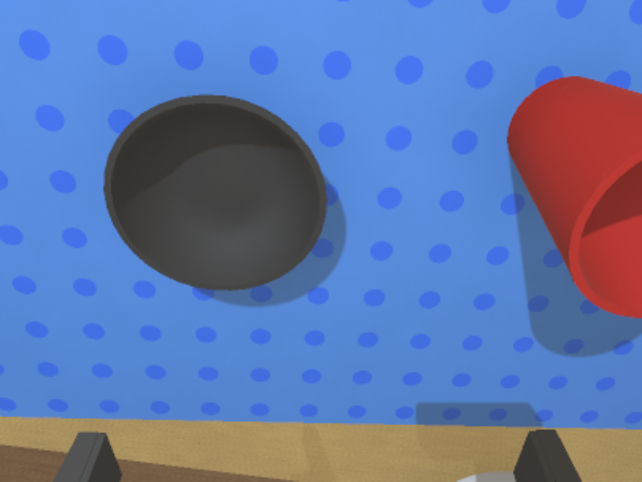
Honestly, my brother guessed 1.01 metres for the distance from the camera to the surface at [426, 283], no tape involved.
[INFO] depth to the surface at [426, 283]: 0.27 metres
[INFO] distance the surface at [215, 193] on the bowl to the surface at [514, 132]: 0.14 metres
